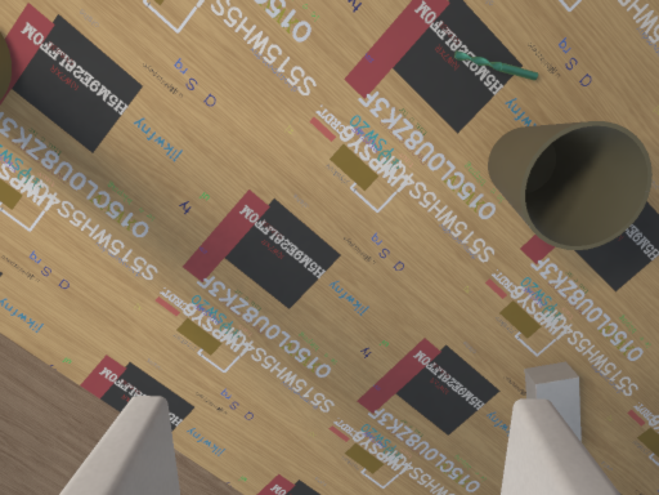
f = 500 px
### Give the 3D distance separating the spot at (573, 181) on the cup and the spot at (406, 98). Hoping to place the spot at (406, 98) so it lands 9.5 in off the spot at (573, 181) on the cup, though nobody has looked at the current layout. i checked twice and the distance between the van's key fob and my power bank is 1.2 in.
6.1 in

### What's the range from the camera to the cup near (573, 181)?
16.2 in

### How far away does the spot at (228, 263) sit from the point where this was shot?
18.4 in

